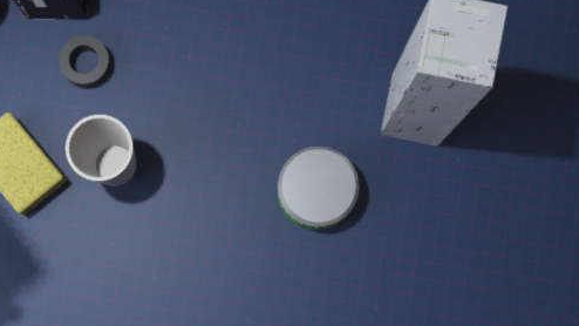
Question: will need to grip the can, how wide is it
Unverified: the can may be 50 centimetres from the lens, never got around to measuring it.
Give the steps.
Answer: Depth ≈ 83.6 cm
Edge pixels: (278, 188), (358, 188)
Size in the image = 358 - 278 = 80 px
Focal length ≈ 800 px
Real size = depth · size in the image / focal length = 83.6 · 80 / 800 = 8.4 cm
